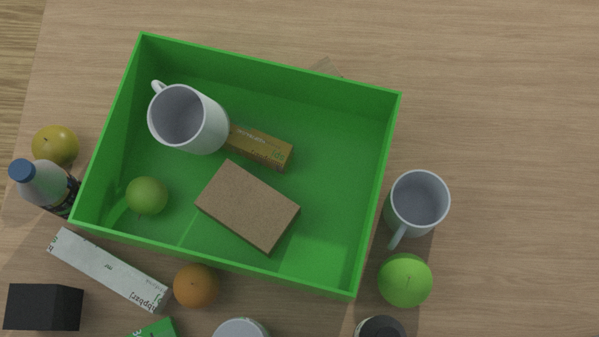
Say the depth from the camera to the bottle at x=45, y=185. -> Estimated at 76 cm.
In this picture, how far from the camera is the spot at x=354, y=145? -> The spot at x=354, y=145 sits about 92.3 cm away.
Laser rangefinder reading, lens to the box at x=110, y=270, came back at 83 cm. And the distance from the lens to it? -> I'll go with the given 83 cm.
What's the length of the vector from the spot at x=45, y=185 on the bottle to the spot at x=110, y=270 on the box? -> I get 15.8 cm.
